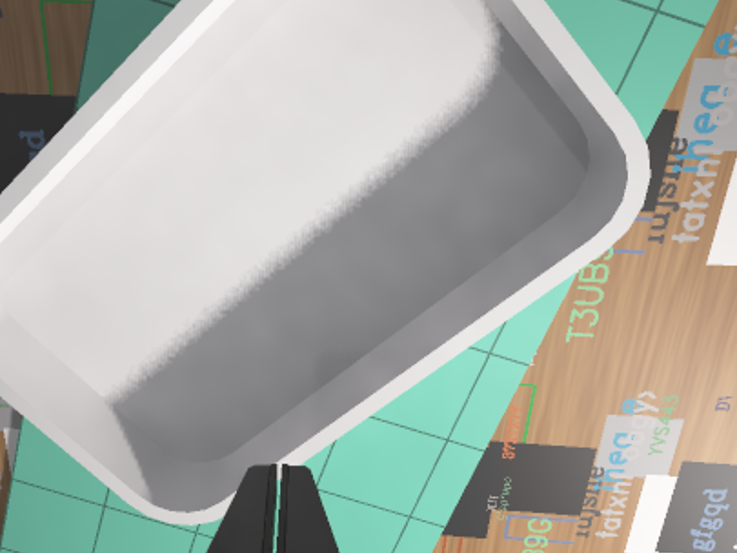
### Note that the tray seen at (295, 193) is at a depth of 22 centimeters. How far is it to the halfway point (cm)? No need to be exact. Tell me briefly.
It works out to 11 centimeters.

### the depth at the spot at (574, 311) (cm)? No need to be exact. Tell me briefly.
That's 25 centimeters.

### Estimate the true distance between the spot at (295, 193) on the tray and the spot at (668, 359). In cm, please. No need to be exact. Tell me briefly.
Straight line: 18 centimeters.

